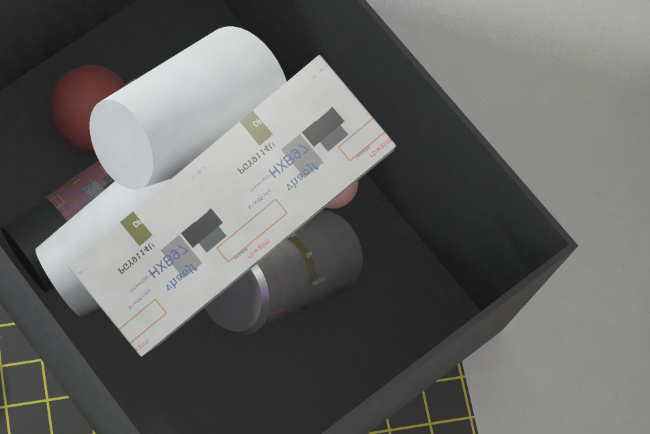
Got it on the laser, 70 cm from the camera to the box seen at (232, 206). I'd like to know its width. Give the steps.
Depth ≈ 70.0 cm (from the question)
Edge pixels: (193, 161), (269, 252)
Size in pixels = sqrt((269 - 193)^2 + (252 - 161)^2) = 119 px
Focal length ≈ 1500 px
True size = depth * size in pixels / focal length = 70.0 * 119 / 1500 = 5.6 cm
